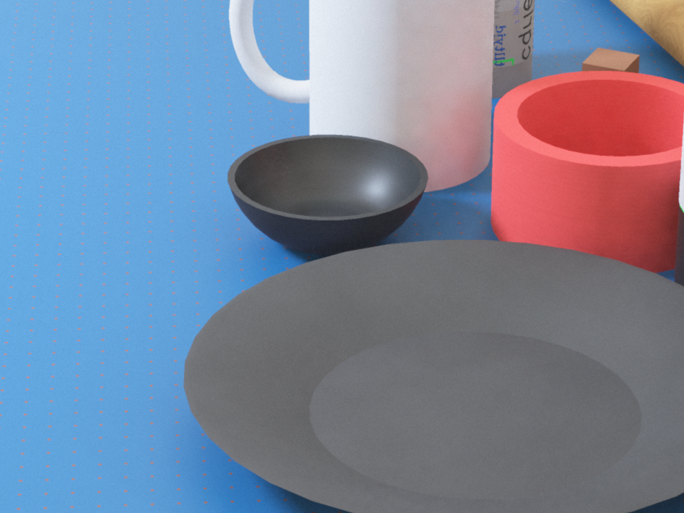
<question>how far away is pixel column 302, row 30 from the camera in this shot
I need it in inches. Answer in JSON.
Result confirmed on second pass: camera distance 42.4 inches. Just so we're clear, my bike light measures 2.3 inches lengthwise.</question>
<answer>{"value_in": 42.4}</answer>
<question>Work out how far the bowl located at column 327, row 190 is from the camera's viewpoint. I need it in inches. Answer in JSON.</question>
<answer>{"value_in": 36.7}</answer>
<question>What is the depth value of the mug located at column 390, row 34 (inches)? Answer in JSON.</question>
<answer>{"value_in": 36.2}</answer>
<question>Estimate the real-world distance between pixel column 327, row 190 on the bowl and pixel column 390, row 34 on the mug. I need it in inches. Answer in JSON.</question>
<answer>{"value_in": 2.3}</answer>
